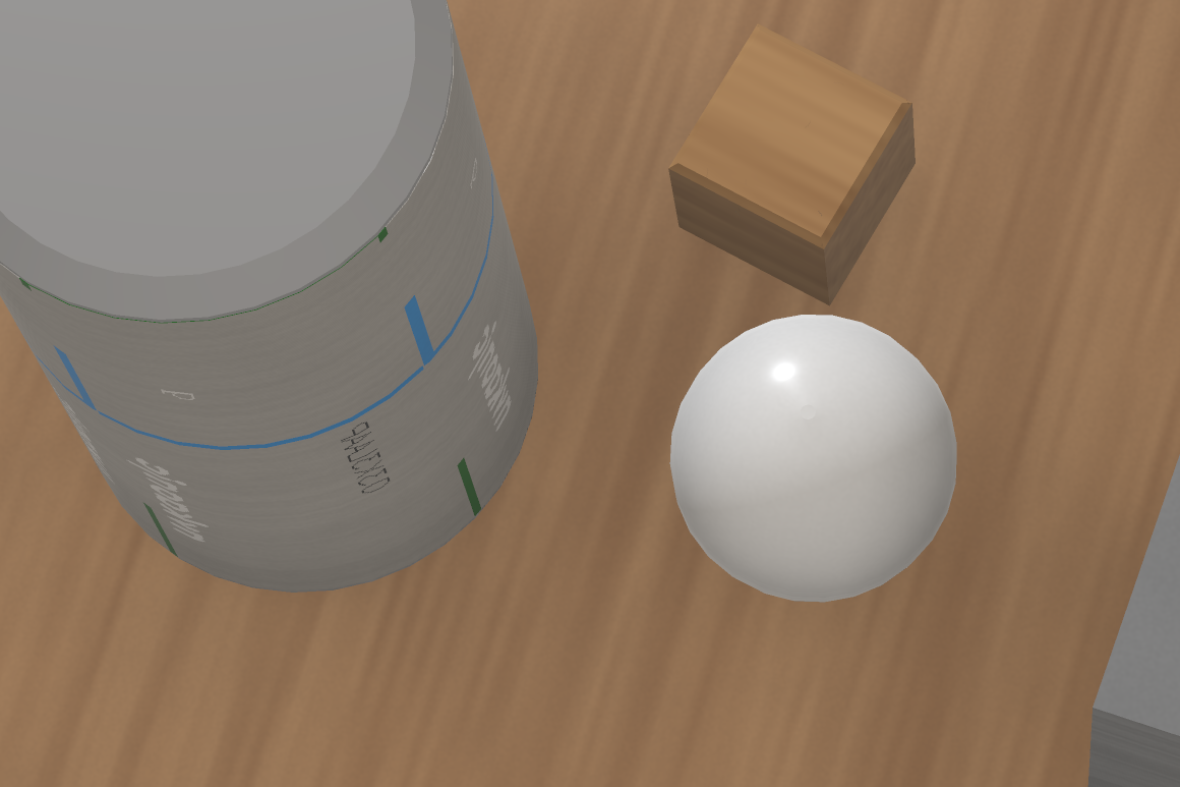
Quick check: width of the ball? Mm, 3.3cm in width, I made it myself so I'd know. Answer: 3.3cm.
